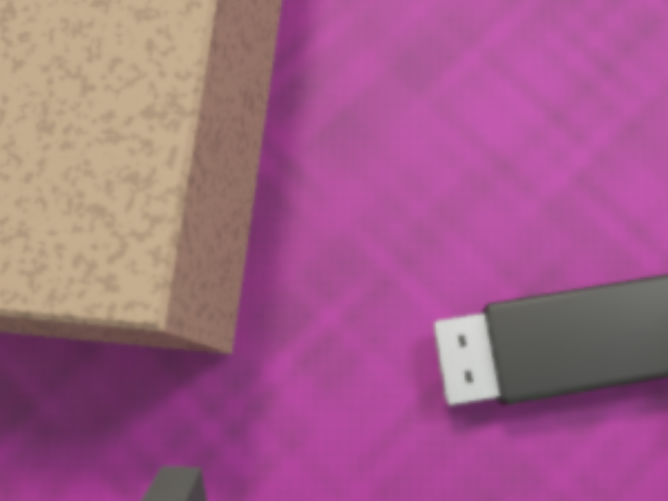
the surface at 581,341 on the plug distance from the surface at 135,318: 2.7in
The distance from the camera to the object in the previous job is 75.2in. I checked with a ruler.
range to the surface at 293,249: 4.7in
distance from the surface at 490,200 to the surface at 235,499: 2.8in
